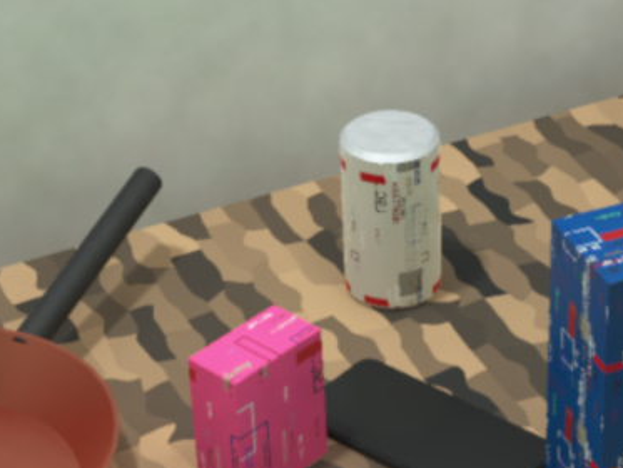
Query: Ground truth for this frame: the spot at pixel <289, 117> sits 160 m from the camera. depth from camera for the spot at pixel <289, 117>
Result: Roughly 159.9 cm. The 160 m figure must have the wrong number or unit.
